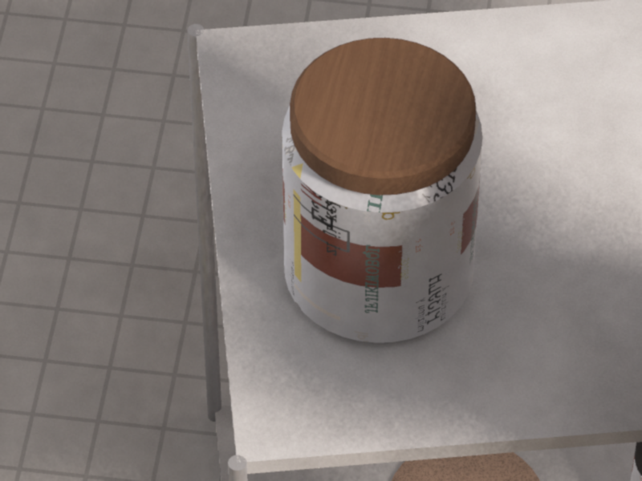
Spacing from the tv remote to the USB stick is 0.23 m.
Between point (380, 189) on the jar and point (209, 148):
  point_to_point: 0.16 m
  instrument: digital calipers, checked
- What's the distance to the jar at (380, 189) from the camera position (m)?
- about 1.11 m
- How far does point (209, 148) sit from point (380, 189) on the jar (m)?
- 0.16 m
